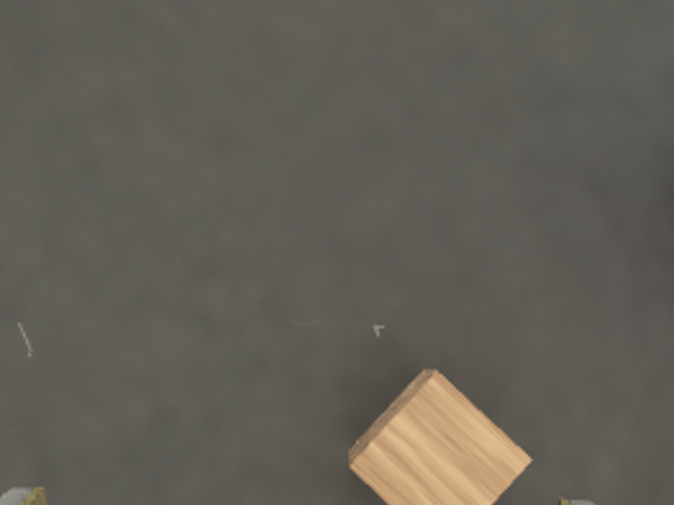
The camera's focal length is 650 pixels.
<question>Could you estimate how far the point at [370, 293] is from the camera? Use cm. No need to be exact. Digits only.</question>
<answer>17</answer>
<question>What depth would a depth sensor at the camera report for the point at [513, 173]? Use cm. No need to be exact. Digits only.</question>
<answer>17</answer>
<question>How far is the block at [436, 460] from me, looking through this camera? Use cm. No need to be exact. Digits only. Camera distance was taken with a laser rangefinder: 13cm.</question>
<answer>13</answer>
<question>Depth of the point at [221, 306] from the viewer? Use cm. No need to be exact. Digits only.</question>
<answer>16</answer>
